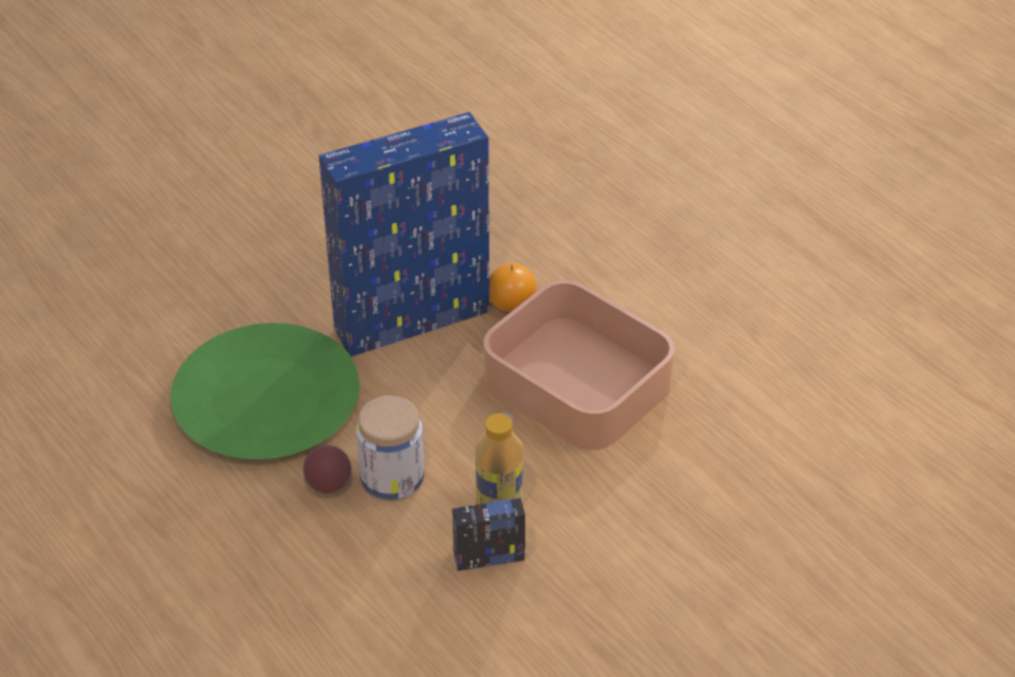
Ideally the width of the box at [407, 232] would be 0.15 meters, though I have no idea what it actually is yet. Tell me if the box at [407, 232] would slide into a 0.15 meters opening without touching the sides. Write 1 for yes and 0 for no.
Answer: 0
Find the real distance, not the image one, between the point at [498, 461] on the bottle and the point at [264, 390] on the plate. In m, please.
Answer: roughly 0.37 meters
